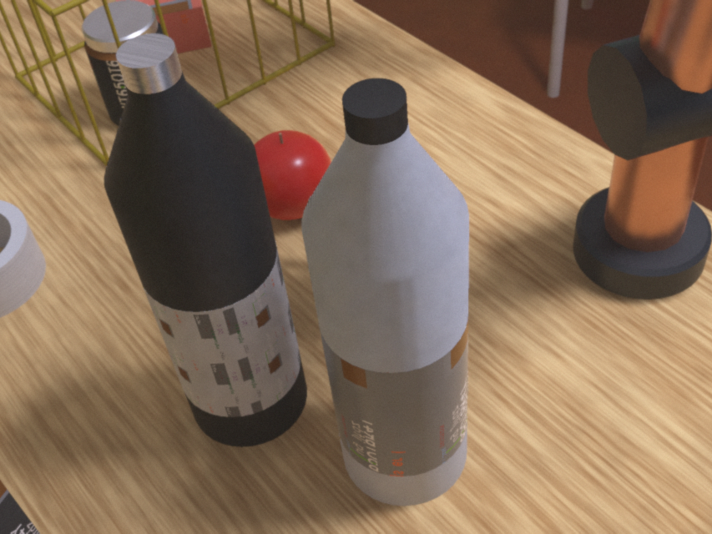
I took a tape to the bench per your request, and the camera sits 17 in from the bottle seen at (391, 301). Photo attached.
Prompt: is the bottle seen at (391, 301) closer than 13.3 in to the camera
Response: no

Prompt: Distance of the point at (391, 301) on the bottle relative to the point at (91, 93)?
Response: 22.9 in

